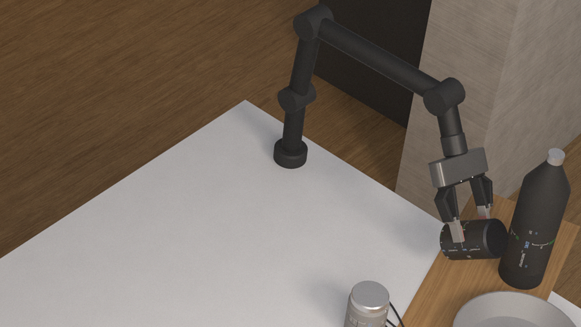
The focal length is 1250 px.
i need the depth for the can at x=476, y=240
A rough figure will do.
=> It's about 2.3 m away.
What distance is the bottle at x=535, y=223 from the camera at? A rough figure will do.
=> Approximately 2.3 m.
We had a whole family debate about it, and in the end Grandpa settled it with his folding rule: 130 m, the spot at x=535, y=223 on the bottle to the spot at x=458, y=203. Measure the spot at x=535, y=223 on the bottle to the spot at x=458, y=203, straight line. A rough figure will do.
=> I think there's been a mix-up: it looks like 1.4 m, not 130 m.
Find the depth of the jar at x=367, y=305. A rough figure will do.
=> It's 2.2 m away.
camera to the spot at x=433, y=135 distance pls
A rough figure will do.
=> 3.6 m or so.
